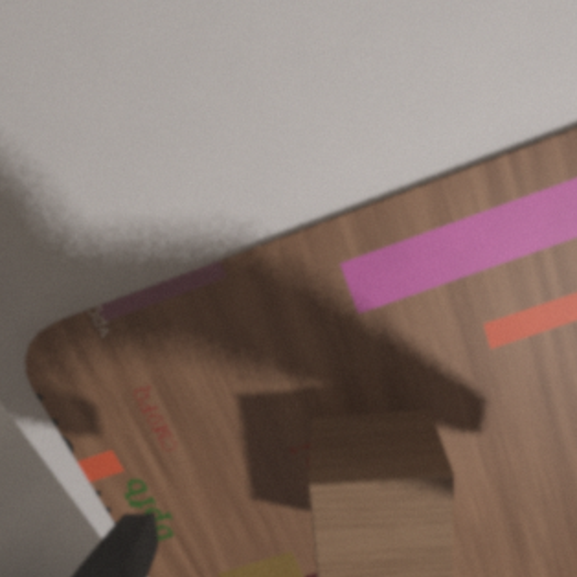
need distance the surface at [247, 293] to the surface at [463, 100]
2.8 inches

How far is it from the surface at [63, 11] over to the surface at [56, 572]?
47.5 inches

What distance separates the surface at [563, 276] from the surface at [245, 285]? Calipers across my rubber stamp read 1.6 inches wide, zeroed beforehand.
3.3 inches

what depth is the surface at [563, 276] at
5.5 inches

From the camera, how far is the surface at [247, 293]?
5.8 inches

